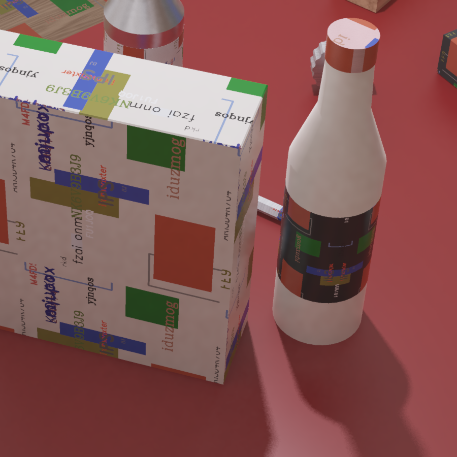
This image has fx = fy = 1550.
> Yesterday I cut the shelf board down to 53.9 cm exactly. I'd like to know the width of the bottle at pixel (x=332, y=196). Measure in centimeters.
5.8
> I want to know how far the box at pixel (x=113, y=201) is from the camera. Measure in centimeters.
91.7
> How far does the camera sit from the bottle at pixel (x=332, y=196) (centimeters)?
93.3
